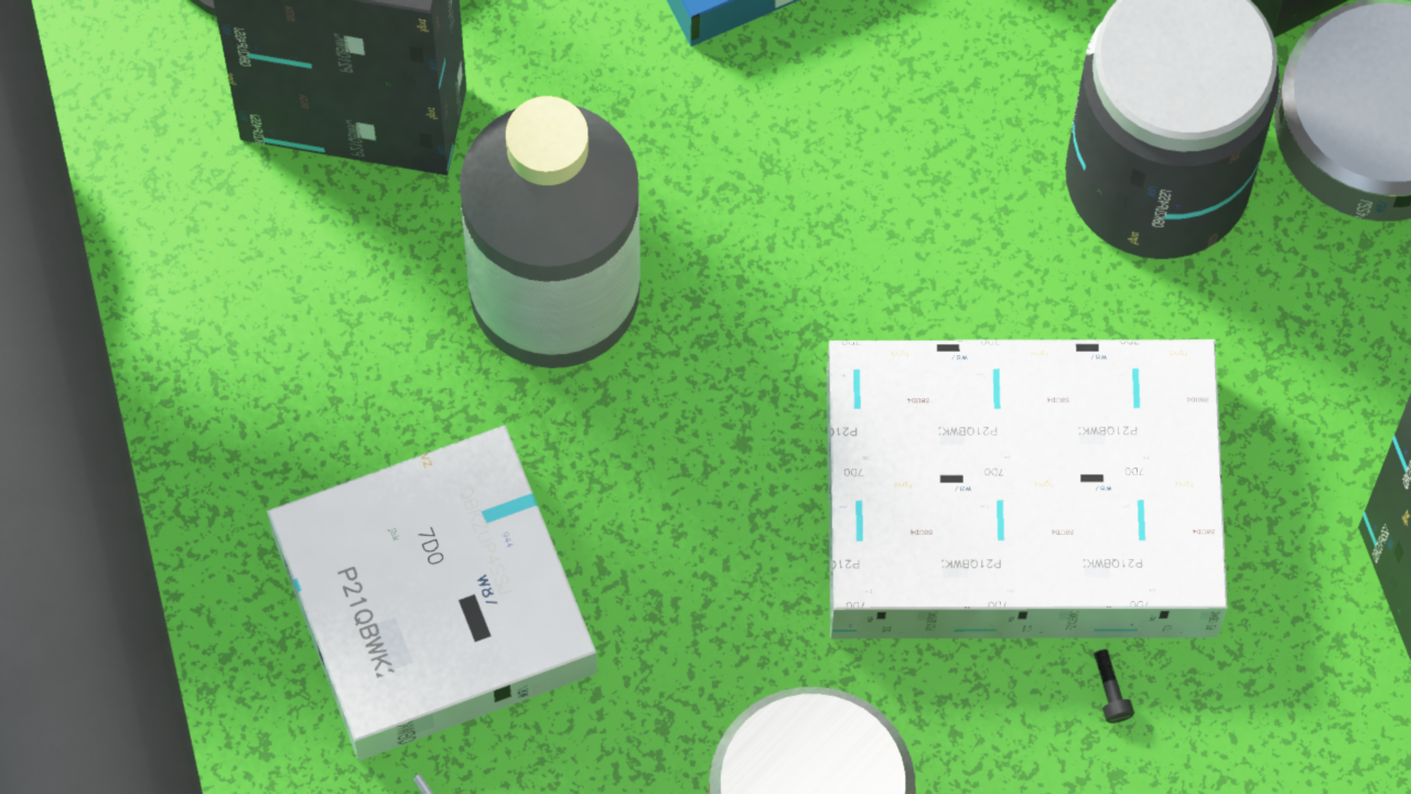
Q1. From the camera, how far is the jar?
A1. around 187 cm

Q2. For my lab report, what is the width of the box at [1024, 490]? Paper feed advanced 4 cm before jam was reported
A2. around 15 cm

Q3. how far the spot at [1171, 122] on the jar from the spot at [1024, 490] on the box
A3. around 15 cm

